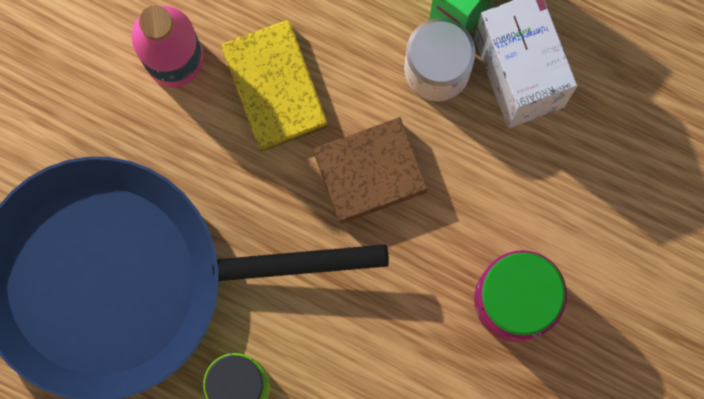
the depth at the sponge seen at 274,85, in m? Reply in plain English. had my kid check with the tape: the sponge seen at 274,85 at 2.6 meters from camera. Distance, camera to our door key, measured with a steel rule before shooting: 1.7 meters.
That's 2.6 meters.
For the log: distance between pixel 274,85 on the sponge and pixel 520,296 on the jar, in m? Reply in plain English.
It comes to 0.3 meters.
